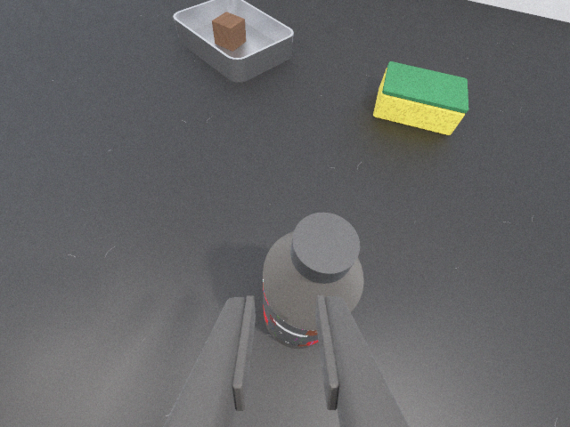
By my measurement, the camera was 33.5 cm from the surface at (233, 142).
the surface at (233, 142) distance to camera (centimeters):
33.5
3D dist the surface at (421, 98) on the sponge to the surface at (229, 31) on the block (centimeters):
26.9
